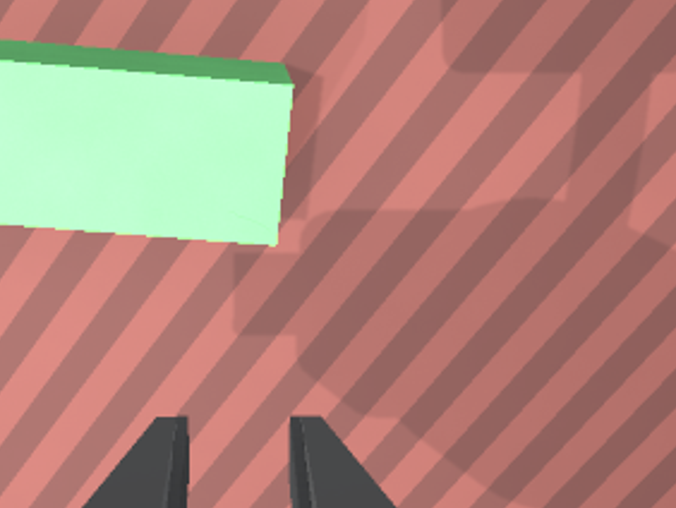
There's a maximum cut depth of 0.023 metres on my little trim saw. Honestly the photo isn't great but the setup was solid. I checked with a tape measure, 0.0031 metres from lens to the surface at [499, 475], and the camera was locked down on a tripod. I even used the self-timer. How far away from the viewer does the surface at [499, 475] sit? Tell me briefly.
That 0.0031 metres doesn't fit this picture. I'd estimate 0.316 metres.
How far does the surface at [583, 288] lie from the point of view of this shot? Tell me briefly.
Approximately 0.292 metres.
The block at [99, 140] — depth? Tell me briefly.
Roughly 0.213 metres.
